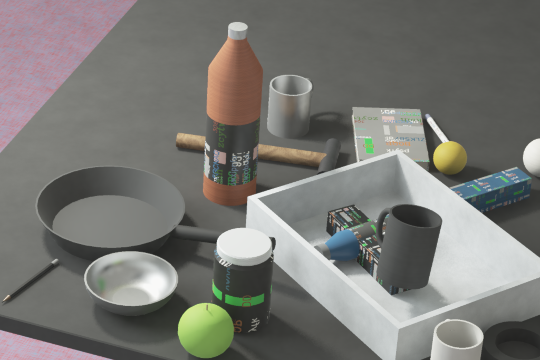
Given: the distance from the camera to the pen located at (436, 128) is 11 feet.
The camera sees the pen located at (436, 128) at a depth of 11 feet.
